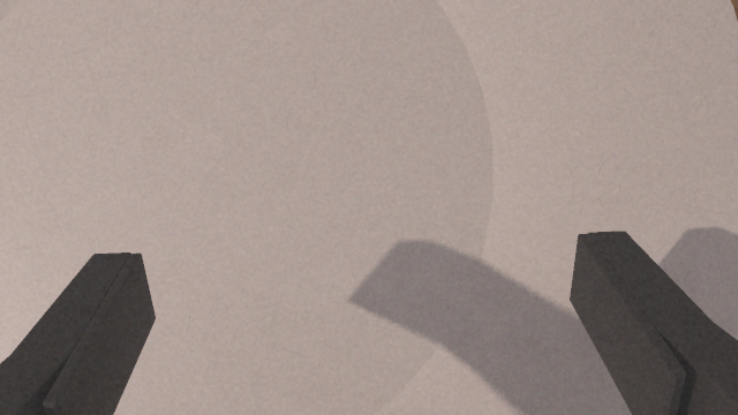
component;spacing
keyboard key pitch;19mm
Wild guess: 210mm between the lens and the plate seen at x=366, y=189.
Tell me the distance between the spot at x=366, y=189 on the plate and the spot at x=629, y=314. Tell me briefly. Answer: roughly 72mm
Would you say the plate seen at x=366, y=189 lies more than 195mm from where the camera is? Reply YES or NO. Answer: NO
